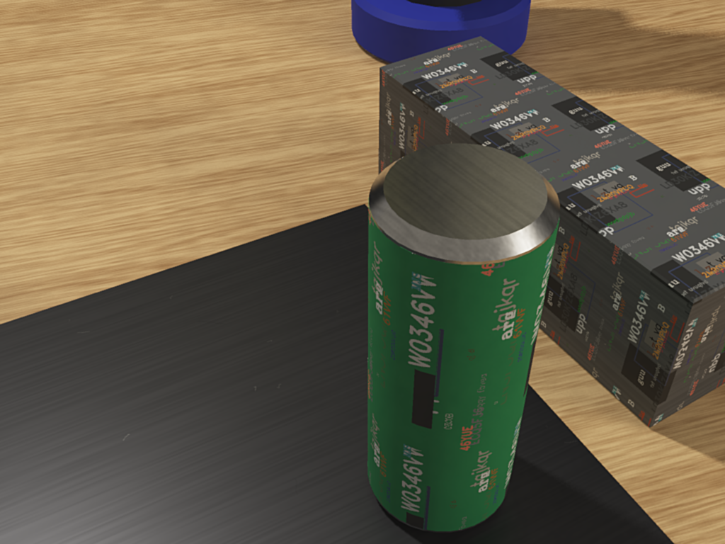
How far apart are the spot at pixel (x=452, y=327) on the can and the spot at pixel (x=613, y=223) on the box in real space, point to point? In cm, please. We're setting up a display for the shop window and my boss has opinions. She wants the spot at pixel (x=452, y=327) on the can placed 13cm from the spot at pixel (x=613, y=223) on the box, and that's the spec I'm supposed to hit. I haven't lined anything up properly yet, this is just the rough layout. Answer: 12.3
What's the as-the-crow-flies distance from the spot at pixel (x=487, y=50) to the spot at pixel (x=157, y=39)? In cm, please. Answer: 26.8
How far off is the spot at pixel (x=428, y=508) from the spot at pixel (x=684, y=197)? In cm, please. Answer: 16
